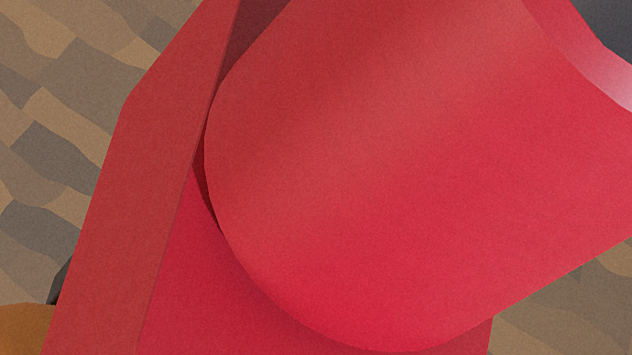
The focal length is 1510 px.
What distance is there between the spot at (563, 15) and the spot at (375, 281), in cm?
about 5.5 cm
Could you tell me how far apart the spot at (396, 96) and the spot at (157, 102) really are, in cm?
about 9.3 cm
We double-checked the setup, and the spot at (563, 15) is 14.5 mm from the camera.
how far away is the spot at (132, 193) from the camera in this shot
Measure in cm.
about 23.9 cm
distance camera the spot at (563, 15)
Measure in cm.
It looks closer to 14.5 cm, so I'd double-check that 14.5 mm.
